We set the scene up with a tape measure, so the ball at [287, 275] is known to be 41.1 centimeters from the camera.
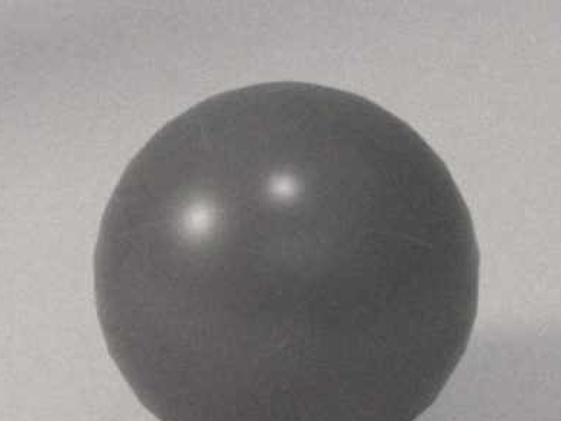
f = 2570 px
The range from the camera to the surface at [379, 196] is 41.8 centimeters.
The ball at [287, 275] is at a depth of 41.1 centimeters.
